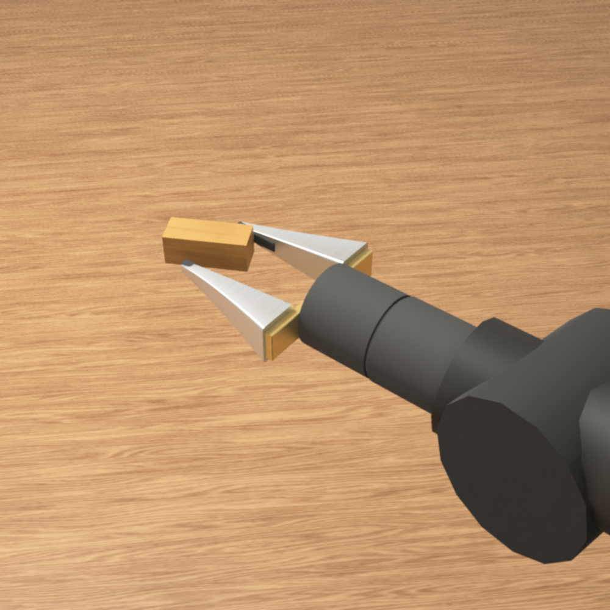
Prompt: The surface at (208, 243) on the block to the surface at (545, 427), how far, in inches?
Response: 11.2 inches.

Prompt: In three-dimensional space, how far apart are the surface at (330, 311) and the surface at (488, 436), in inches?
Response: 5.3 inches.

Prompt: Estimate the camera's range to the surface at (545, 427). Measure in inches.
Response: 18.8 inches.

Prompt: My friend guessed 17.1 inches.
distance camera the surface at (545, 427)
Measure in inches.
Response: 18.8 inches.

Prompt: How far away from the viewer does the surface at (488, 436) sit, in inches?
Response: 20.1 inches.

